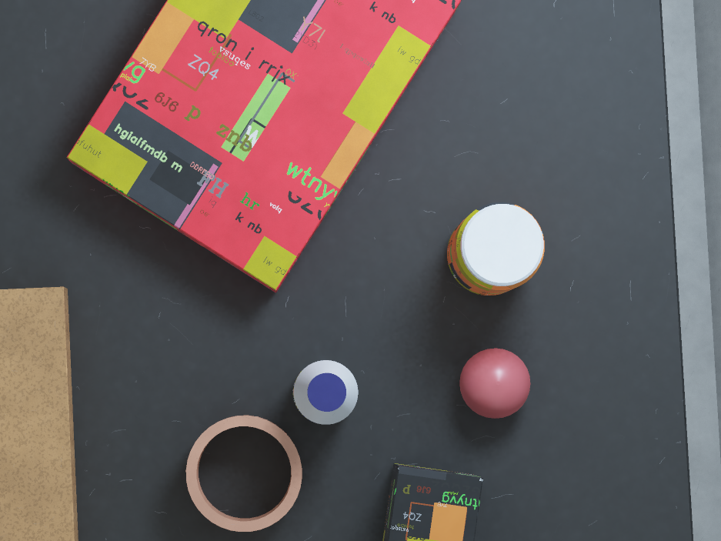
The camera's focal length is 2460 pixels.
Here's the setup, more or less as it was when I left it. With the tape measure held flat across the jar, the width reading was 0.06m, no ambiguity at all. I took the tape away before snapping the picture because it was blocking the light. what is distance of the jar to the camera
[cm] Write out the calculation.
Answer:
Actual size ≈ 6.0 cm (your figure)
Endpoints: (467, 216), (524, 283)
Size in pixels = sqrt((524 - 467)^2 + (283 - 216)^2) = 88 px
Distance from the camera = focal length * actual size / size in pixels = 2460 * 6.0 / 88 = 167.7 cm
